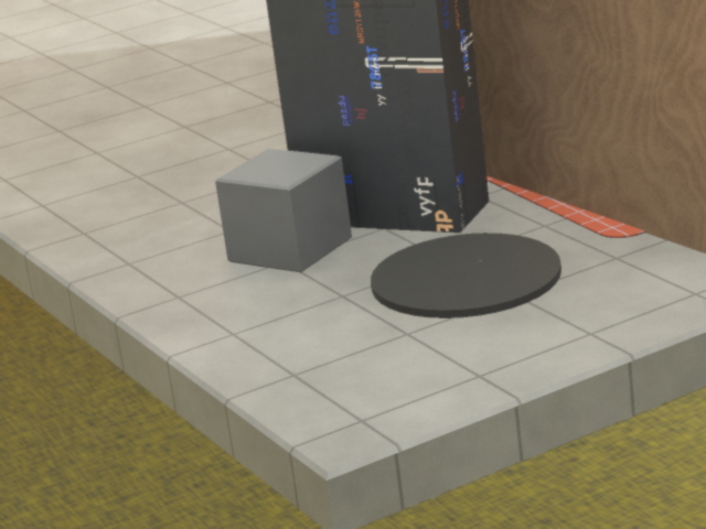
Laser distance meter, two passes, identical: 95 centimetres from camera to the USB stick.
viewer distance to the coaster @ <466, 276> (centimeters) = 92.1
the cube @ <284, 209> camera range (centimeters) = 94.7
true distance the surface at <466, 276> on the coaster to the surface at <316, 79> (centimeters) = 13.1
